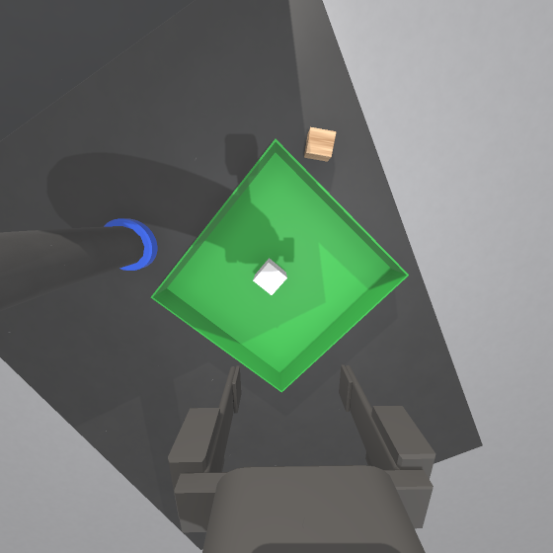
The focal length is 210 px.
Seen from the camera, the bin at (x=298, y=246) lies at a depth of 37.8 cm.
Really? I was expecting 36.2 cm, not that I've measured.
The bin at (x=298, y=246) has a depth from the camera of 37.8 cm.
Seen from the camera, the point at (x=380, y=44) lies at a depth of 104.4 cm.
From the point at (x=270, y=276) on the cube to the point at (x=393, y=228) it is 24 cm.
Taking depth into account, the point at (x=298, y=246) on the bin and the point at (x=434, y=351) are 37.2 cm apart.
